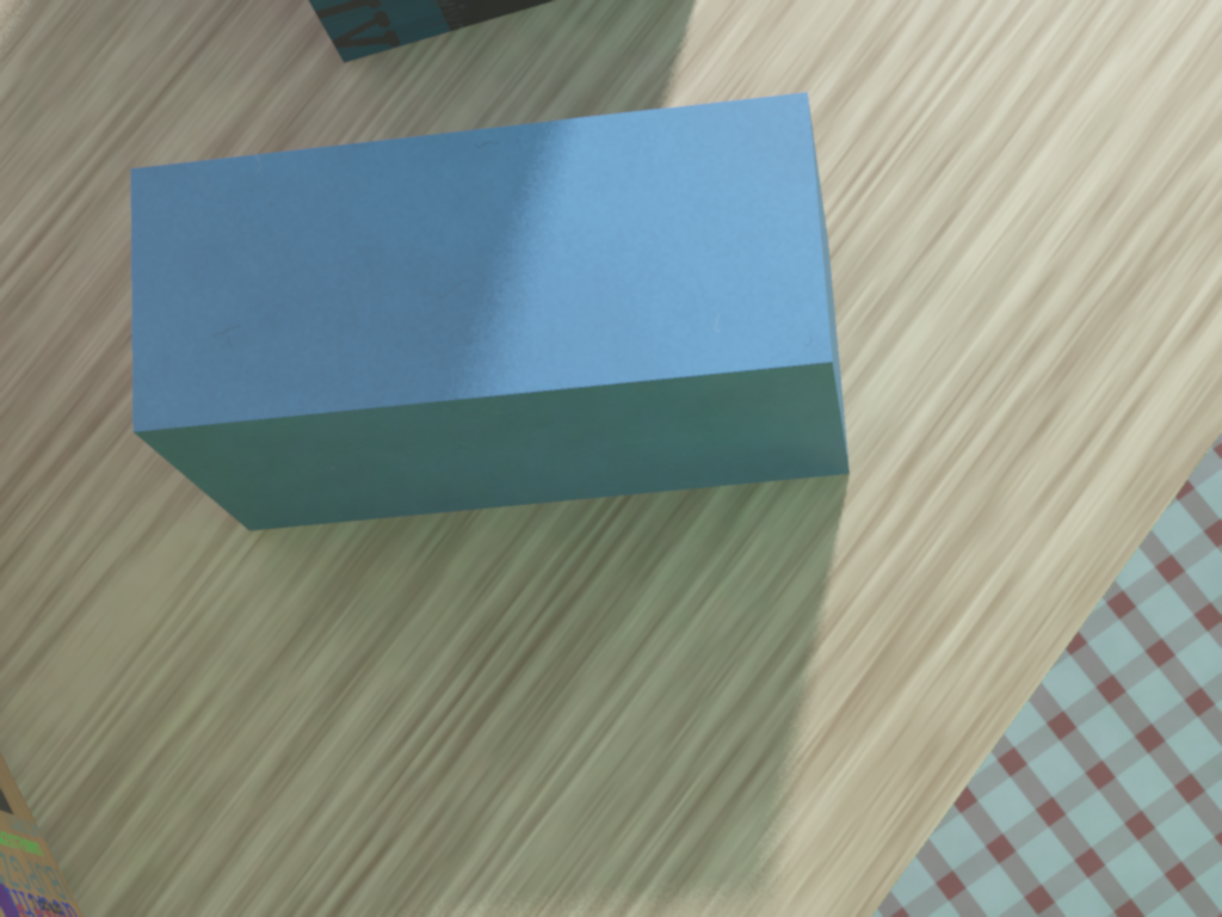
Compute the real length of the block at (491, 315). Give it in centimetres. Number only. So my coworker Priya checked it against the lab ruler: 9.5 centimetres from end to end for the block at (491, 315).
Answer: 9.5
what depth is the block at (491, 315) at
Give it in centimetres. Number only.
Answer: 32.5
